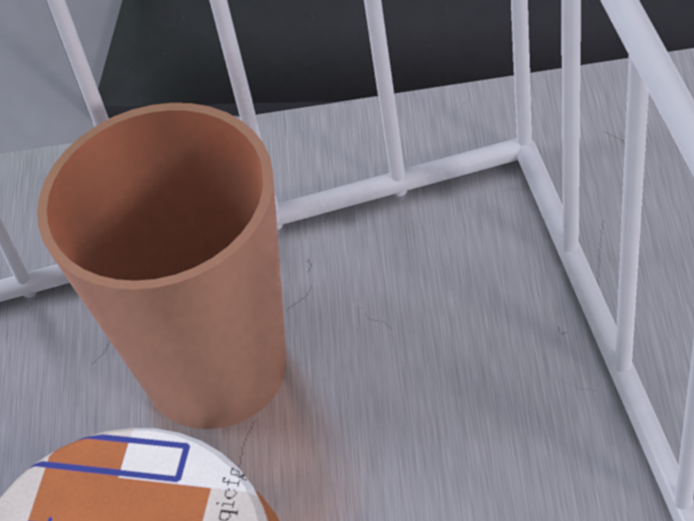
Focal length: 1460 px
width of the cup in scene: 66 millimetres
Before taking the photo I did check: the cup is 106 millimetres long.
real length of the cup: 106 millimetres
